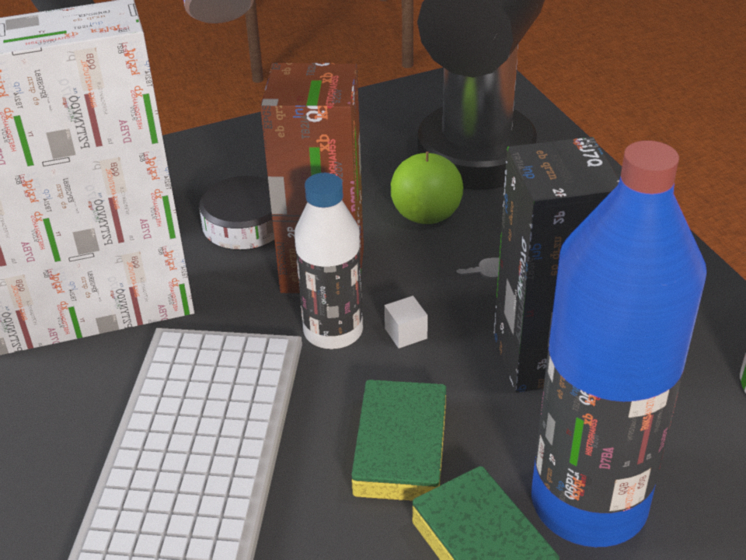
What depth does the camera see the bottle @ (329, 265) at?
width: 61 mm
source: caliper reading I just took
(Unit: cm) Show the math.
Actual size ≈ 6.1 cm (your figure)
Opposite edges: (297, 262), (359, 259)
Size in the image = √((359 − 297)² + (262 − 259)²) = 62 px
Focal length ≈ 1050 px
Depth = focal length × actual size ÷ size in the image = 1050 × 6.1 ÷ 62 = 103.3 cm
